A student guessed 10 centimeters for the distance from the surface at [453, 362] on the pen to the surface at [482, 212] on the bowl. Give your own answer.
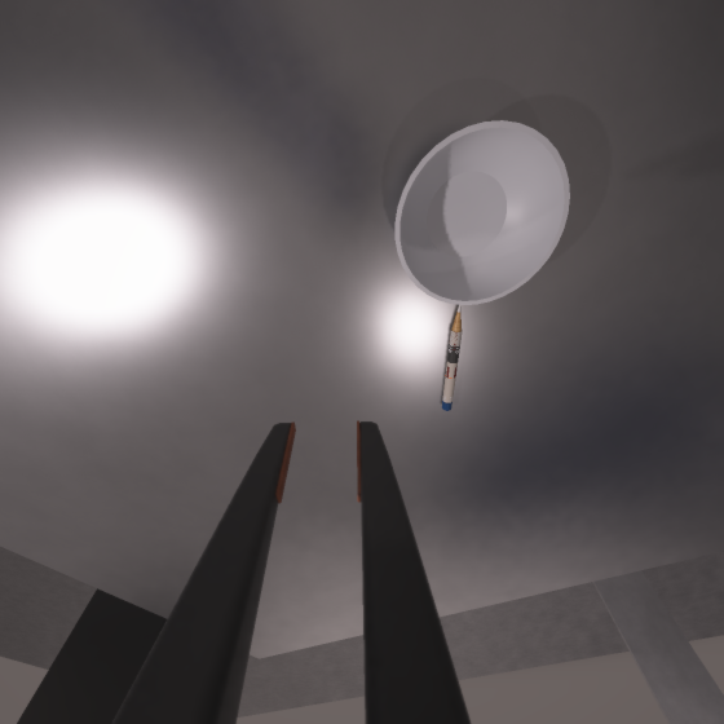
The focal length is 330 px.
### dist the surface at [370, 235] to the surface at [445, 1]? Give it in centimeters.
~12.2 centimeters

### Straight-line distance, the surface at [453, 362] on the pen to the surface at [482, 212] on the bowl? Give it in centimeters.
~11.8 centimeters

